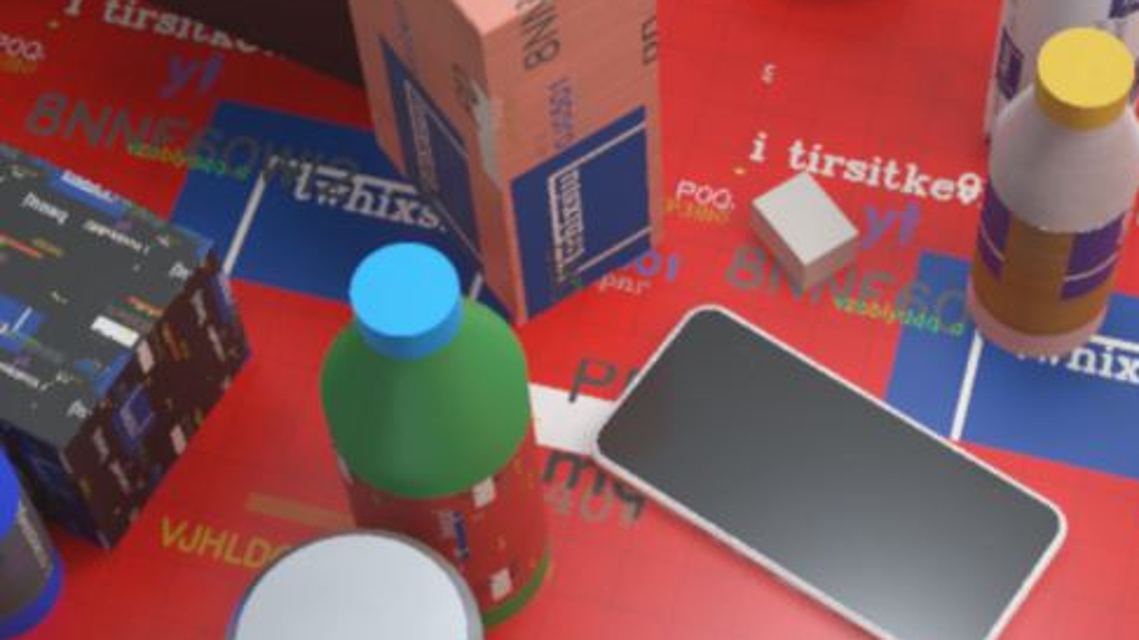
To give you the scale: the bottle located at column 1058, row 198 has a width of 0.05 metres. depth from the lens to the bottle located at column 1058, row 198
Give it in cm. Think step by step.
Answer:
Real span ≈ 5.0 cm (given)
Edge pixels: (987, 179), (1133, 206)
Span in the image = √((1133 − 987)² + (206 − 179)²) = 148 px
Focal length ≈ 2550 px
Depth = focal length × real span ÷ span in the image = 2550 × 5.0 ÷ 148 = 86.1 cm
